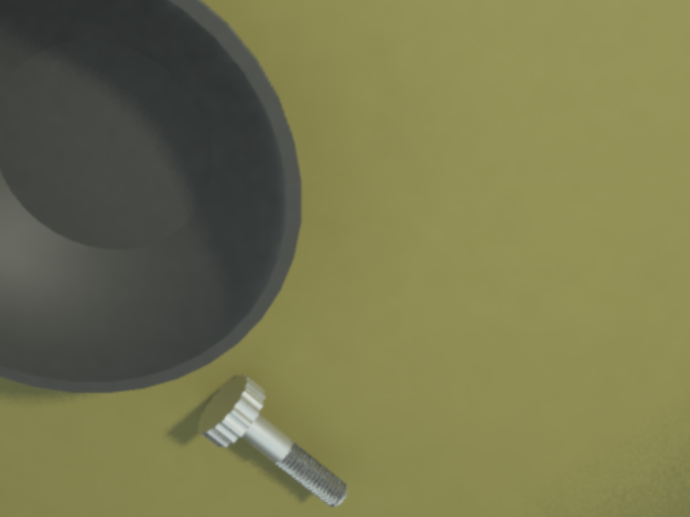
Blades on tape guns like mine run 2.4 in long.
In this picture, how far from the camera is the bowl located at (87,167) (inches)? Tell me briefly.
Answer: Somewhere near 6.8 in.
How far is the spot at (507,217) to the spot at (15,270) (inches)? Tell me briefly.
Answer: Estimated: 4.7 in.
